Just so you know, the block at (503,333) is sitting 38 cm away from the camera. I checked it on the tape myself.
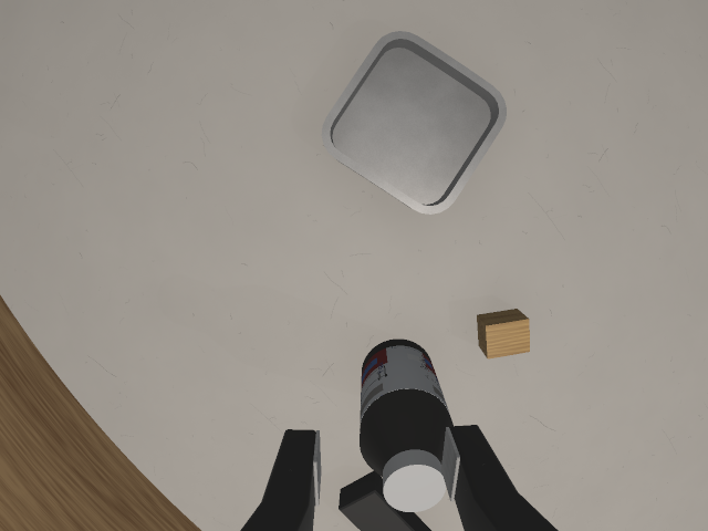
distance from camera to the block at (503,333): 38 cm.
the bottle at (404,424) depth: 28.1 cm.
